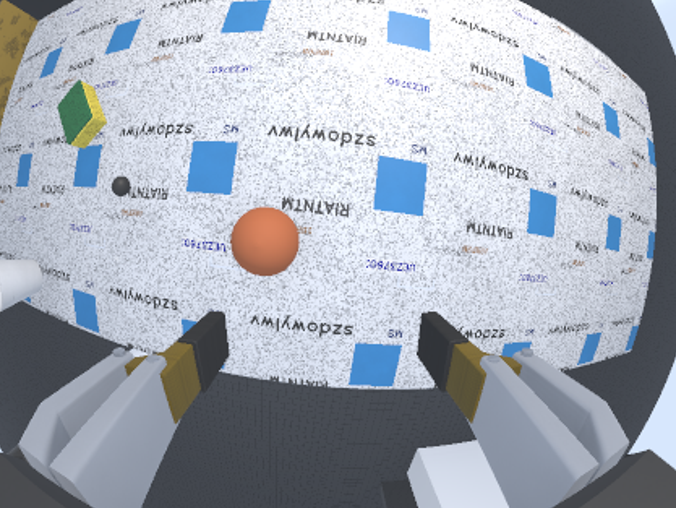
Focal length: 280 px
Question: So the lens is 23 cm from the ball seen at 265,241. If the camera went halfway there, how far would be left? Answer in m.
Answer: 0.115

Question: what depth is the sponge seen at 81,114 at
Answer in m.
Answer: 0.221

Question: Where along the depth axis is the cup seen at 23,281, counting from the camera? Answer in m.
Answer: 0.233

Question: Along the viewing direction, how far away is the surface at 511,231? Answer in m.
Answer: 0.31

